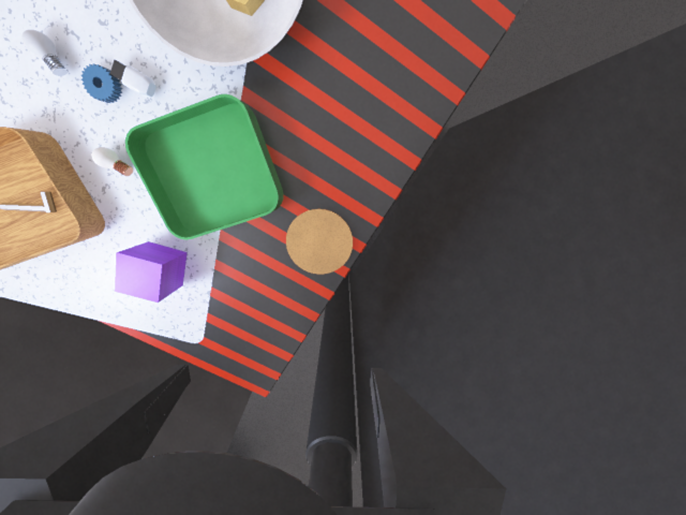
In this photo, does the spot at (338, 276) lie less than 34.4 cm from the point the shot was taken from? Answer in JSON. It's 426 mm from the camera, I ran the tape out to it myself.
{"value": false}

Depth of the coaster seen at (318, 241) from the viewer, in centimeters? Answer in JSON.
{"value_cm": 40.4}

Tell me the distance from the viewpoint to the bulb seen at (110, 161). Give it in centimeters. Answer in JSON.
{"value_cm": 35.2}

